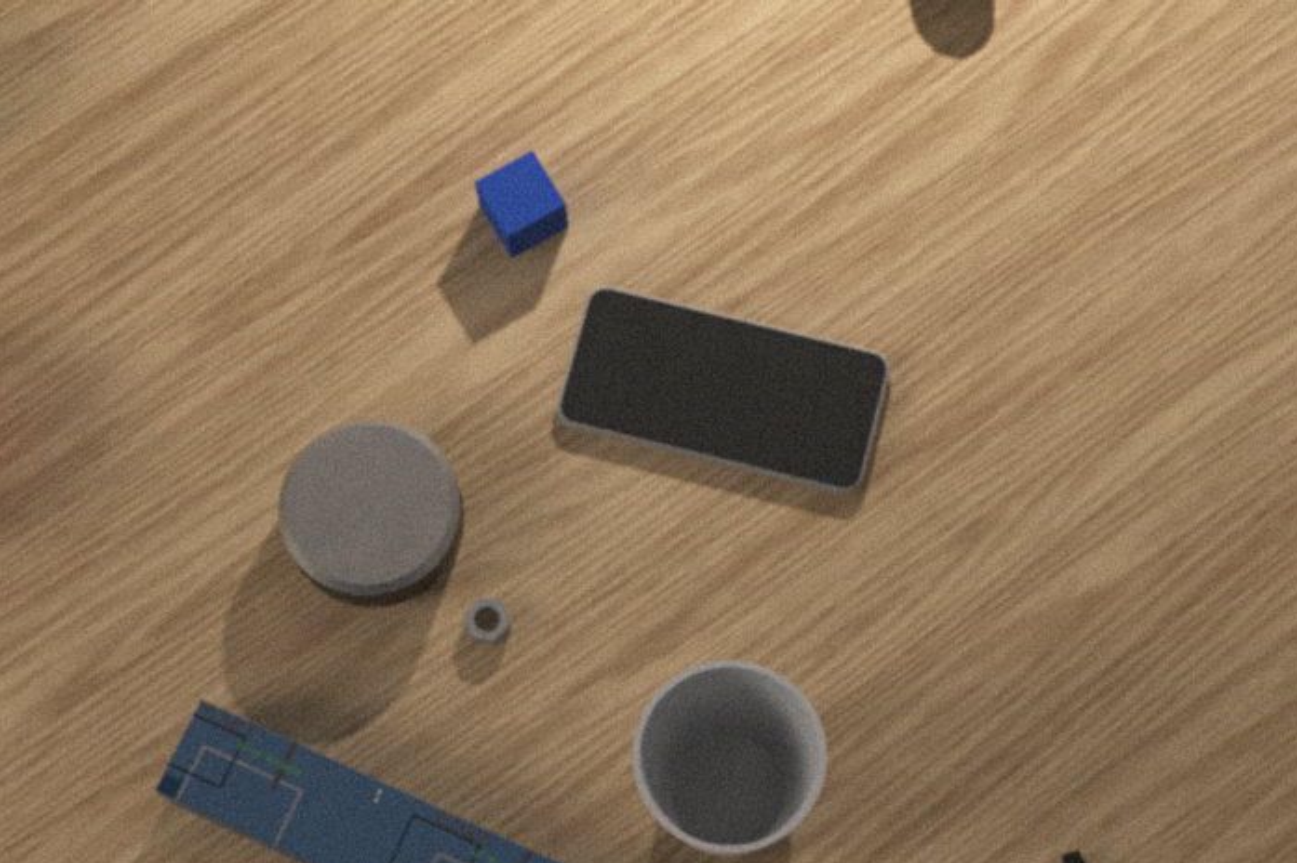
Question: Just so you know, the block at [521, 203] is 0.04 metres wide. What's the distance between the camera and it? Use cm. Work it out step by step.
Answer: Actual size ≈ 4.0 cm (from the question)
Endpoints: (490, 221), (553, 186)
Size in the image = sqrt((553 - 490)^2 + (221 - 186)^2) = 72 px
Focal length ≈ 2910 px
Distance from the camera = focal length * actual size / size in the image = 2910 * 4.0 / 72 = 161.7 cm
